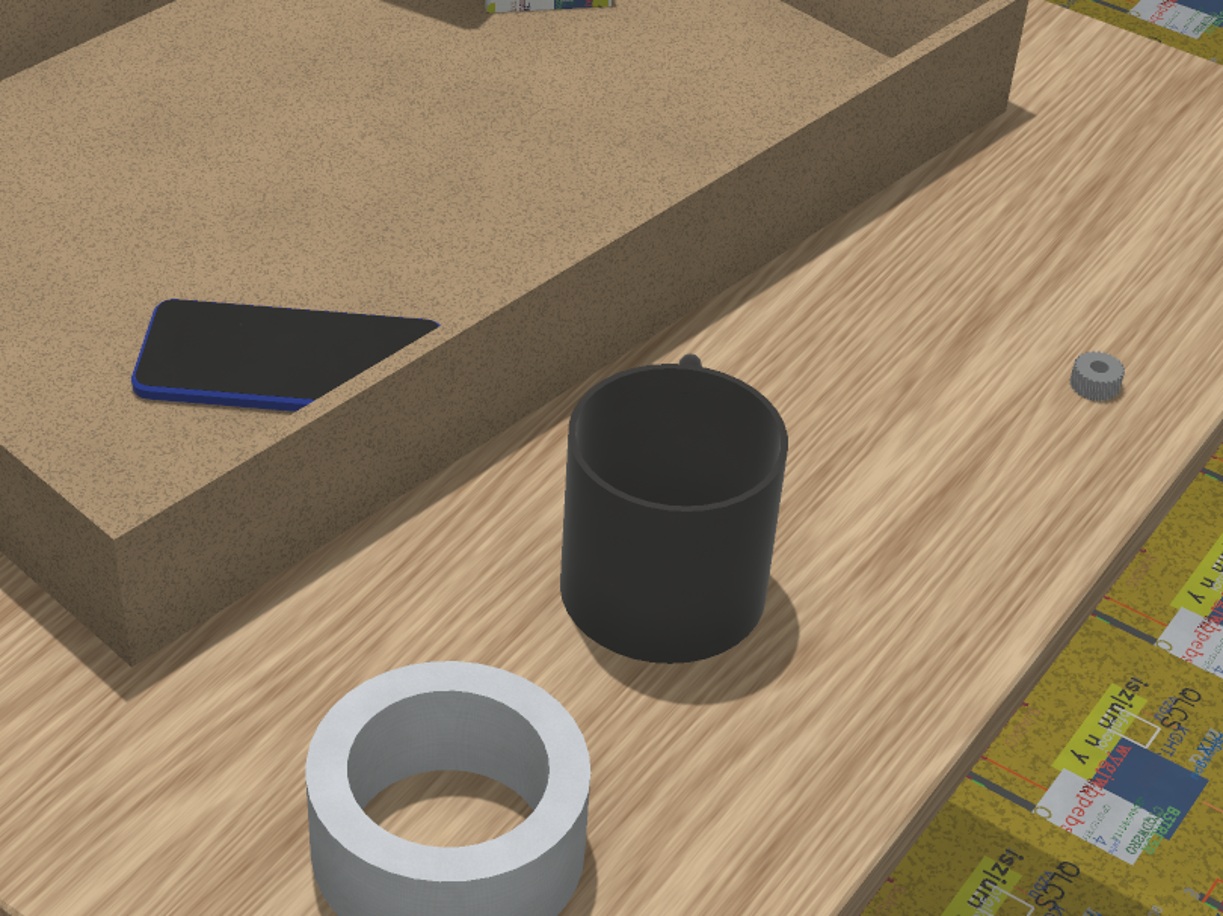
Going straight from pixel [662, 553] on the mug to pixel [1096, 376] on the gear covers 28.5 cm.
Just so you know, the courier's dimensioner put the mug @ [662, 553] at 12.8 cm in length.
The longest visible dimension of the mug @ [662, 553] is 12.8 cm.
